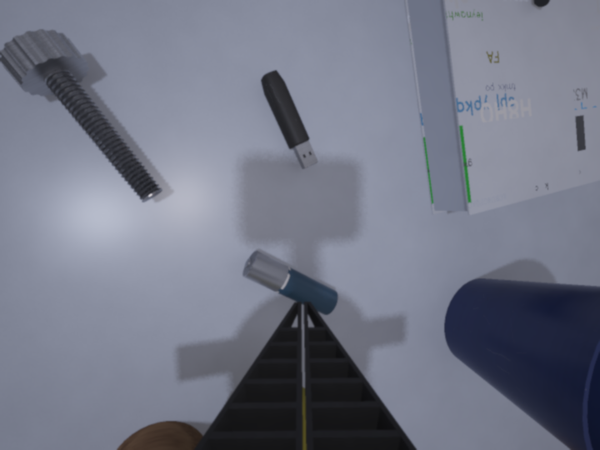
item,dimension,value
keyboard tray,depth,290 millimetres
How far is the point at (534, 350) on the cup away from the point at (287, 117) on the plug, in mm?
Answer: 160 millimetres
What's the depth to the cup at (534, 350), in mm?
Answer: 138 millimetres
